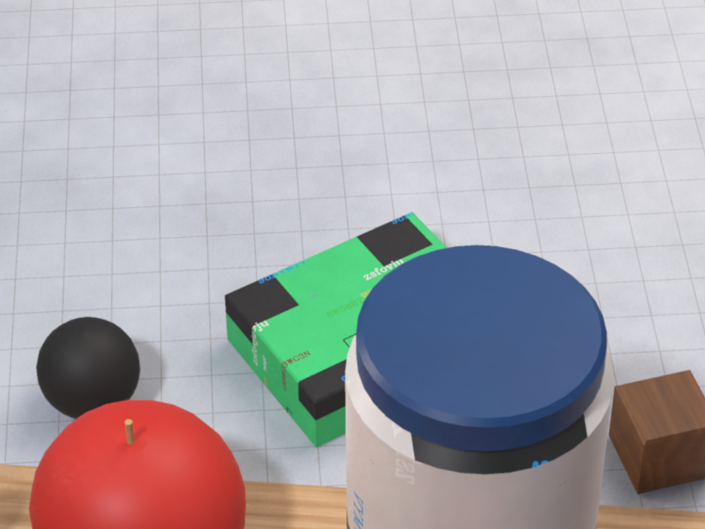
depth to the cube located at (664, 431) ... 0.8m
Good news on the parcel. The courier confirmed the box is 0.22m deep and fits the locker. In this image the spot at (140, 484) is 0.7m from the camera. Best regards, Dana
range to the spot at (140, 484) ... 0.7m
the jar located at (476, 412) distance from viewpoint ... 0.63m
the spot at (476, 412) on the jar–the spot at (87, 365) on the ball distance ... 0.2m
